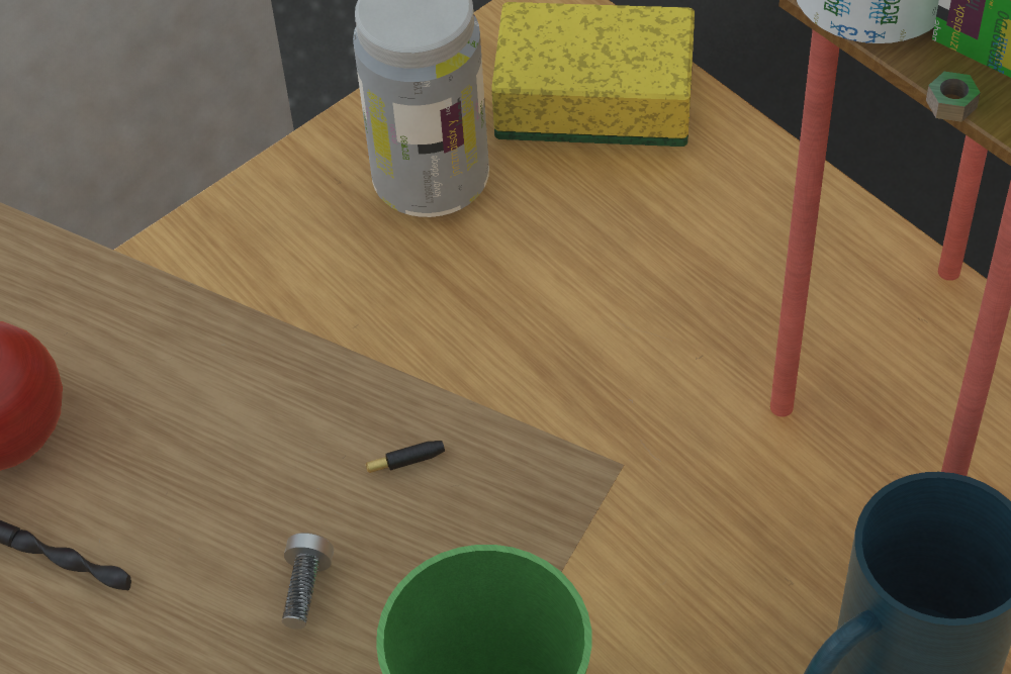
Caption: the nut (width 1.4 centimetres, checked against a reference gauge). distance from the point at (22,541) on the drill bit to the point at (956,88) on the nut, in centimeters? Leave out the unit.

38.3

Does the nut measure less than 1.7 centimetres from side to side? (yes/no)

Yes

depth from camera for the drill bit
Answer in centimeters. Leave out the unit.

77.4

